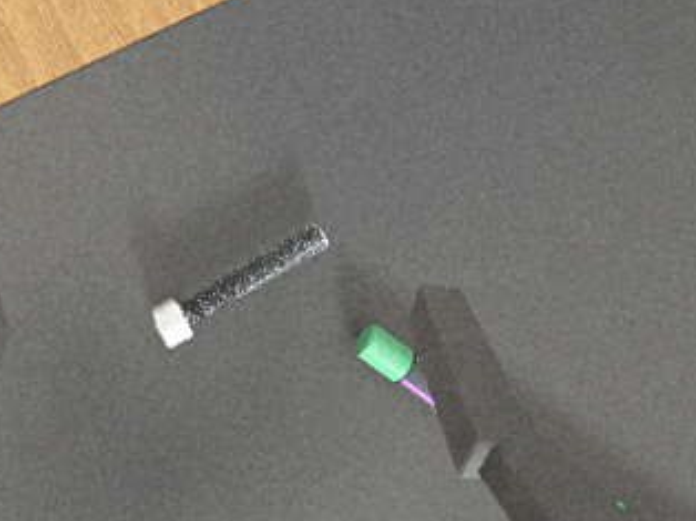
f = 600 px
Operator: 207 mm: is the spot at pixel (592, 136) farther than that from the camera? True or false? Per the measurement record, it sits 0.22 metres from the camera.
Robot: True.
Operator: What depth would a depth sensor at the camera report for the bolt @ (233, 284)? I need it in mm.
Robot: 174 mm.
